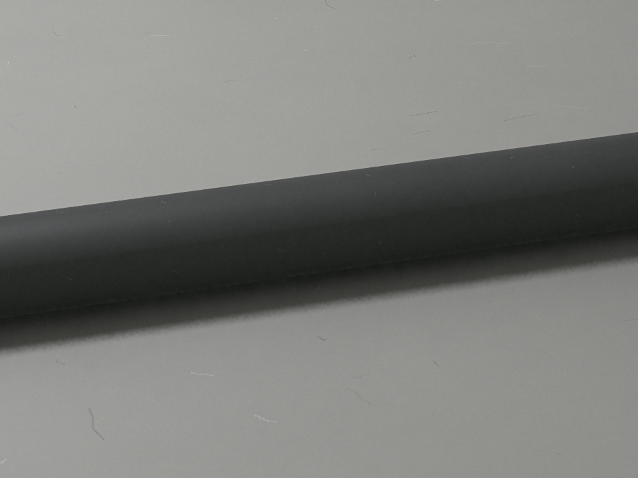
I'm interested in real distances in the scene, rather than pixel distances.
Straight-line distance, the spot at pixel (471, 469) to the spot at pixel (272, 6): 282 mm.
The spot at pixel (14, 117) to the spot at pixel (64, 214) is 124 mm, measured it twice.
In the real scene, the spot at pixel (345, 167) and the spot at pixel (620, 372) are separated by 127 mm, point to point.
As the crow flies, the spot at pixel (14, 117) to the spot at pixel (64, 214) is 124 mm.
